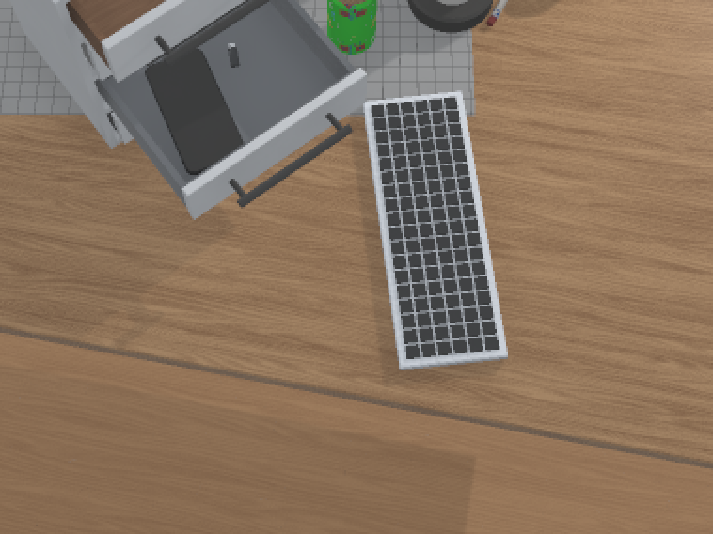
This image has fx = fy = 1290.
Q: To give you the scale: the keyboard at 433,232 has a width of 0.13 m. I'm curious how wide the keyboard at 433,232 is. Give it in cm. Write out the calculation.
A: True size ≈ 13.0 cm (from the question)
Answer: 13.0 cm
